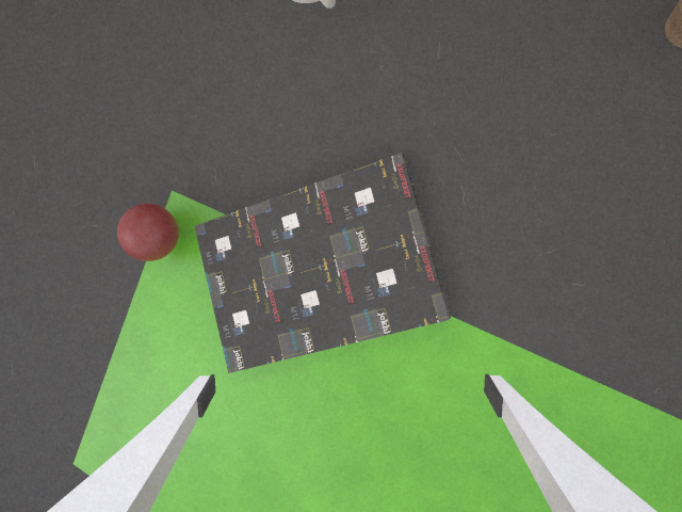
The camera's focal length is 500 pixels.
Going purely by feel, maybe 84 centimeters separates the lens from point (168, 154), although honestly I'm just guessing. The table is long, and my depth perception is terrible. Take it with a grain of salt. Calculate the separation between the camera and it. 50.1 centimeters
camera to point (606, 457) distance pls 37.1 centimeters
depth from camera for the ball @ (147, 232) 44.7 centimeters
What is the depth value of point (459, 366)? 40.6 centimeters
